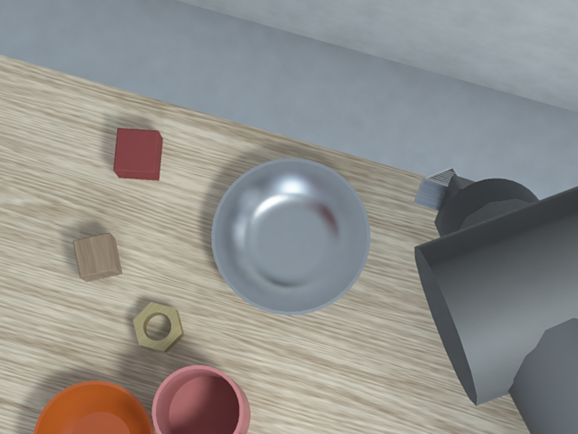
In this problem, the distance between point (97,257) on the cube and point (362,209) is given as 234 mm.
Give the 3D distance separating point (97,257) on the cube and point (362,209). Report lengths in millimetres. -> 234 millimetres, going by the figure you gave.
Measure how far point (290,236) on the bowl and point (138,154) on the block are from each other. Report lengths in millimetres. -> It comes to 153 millimetres.
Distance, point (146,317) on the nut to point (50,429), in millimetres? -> It comes to 125 millimetres.
